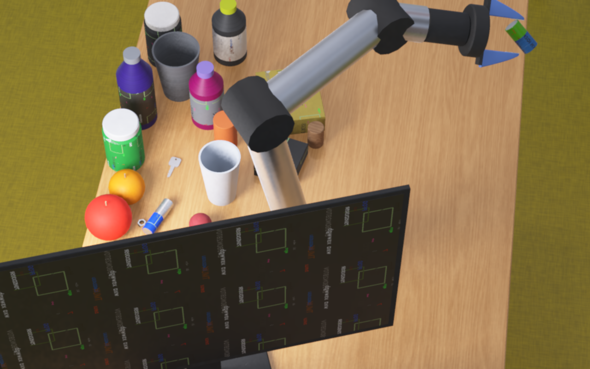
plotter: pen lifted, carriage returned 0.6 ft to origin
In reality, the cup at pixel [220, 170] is 0.2 ft wide.
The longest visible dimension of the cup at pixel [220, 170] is 0.4 ft.
